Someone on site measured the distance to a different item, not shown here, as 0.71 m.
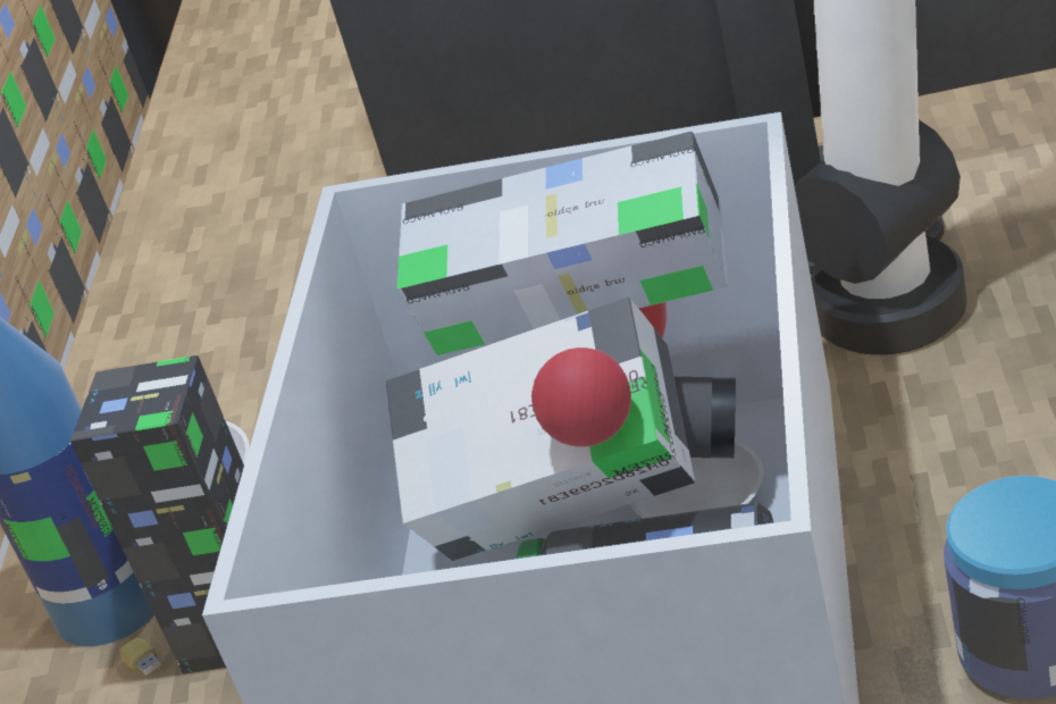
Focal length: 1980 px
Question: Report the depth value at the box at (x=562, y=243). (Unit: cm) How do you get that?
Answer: True size ≈ 20.1 cm
Edge pixels: (398, 286), (719, 206)
Apparent size = √((719 − 398)² + (286 − 206)²) = 331 px
Depth = focal length × true size ÷ apparent size = 1980 × 20.1 ÷ 331 = 120.2 cm
